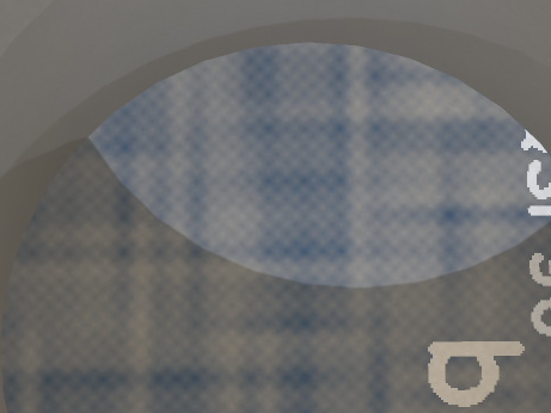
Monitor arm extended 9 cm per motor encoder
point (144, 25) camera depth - 22.6 cm.
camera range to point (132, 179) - 24.7 cm.
